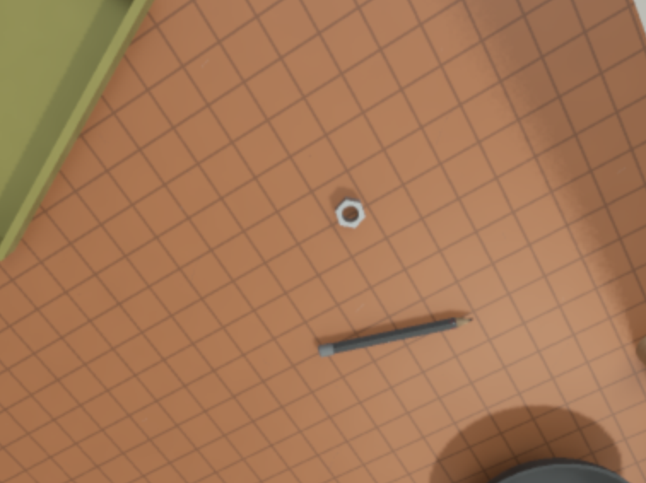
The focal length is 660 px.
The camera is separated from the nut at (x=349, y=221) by 414 mm.
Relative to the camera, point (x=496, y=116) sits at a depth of 398 mm.
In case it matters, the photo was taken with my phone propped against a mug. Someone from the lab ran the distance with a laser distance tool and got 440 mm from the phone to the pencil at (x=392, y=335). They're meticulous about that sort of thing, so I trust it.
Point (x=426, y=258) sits 429 mm from the camera.
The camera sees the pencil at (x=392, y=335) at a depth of 440 mm.
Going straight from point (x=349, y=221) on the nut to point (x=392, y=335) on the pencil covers 85 mm.
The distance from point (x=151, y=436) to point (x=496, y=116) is 324 mm.
